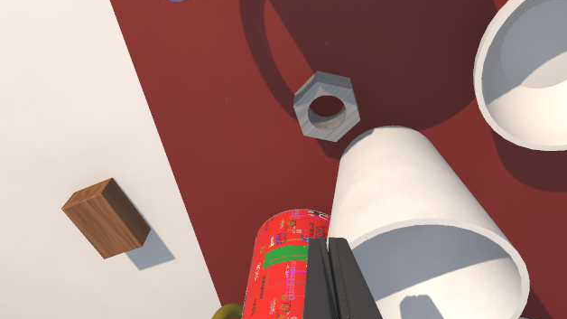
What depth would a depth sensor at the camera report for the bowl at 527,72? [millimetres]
I'd estimate 236 mm.
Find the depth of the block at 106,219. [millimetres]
Somewhere near 288 mm.
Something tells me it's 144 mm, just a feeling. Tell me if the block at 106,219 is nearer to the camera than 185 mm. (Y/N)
N
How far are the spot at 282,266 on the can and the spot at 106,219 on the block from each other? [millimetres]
About 121 mm, straight-line.
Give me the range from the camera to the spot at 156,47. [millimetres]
I'd estimate 246 mm.
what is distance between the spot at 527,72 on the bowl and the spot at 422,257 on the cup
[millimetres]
113 mm or so.
